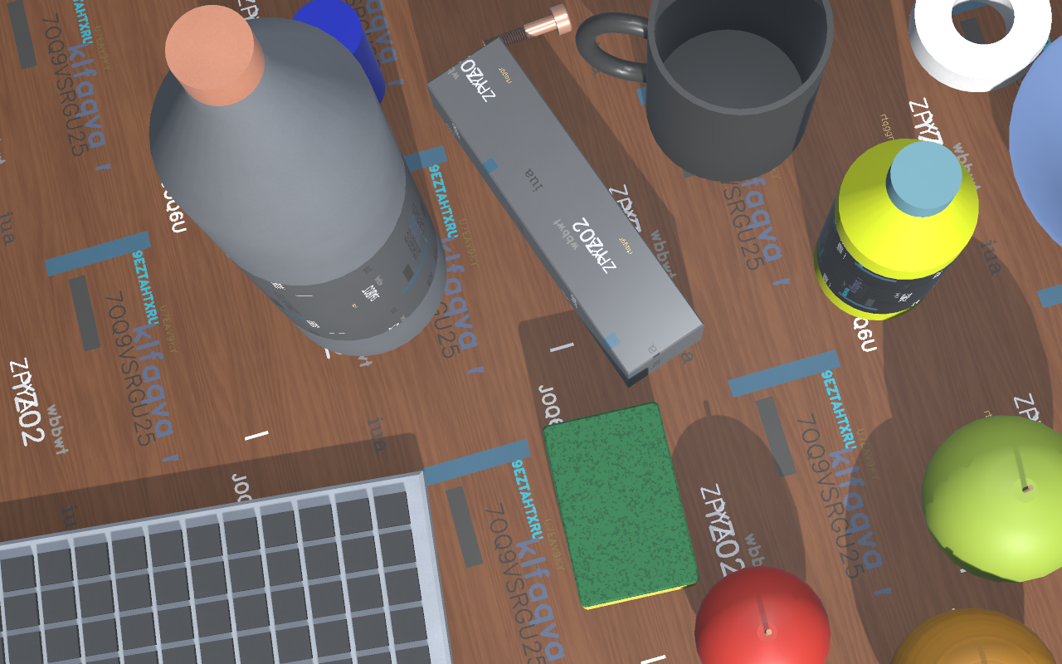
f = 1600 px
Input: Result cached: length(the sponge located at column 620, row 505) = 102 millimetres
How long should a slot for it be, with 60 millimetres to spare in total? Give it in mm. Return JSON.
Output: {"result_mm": 162}
